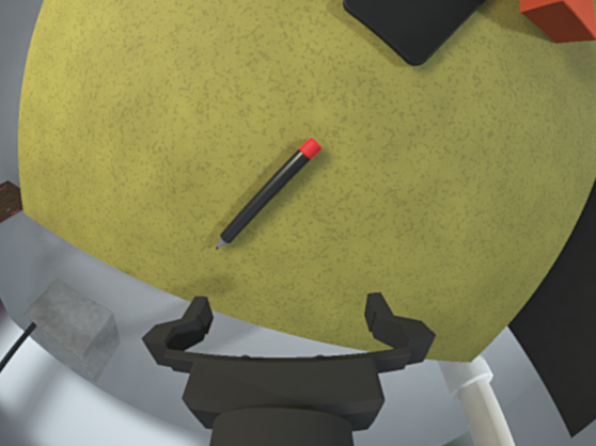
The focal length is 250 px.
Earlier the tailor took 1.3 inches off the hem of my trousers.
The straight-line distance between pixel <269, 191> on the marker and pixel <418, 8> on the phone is 7.3 inches.
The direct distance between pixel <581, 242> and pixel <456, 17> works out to 24.2 inches.
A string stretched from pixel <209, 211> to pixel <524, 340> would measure 29 inches.
